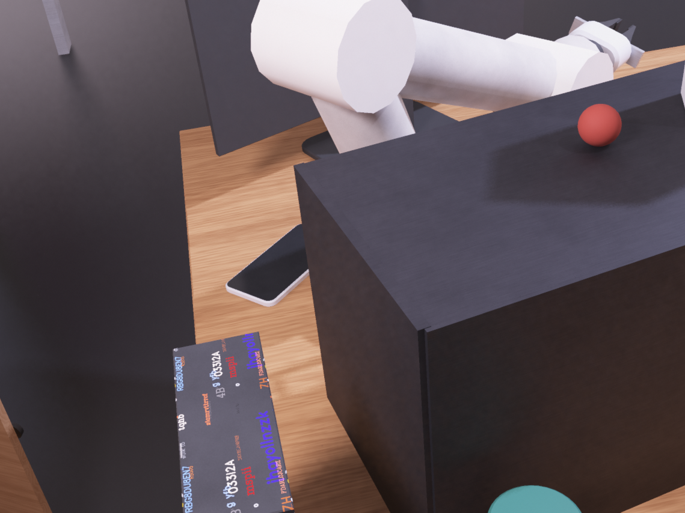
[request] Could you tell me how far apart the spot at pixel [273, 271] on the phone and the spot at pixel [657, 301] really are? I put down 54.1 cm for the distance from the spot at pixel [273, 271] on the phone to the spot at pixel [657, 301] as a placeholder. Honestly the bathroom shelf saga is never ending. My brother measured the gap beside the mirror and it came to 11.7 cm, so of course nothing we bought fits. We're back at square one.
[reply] Approximately 52.6 cm
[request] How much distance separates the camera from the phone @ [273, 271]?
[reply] Approximately 100.3 cm
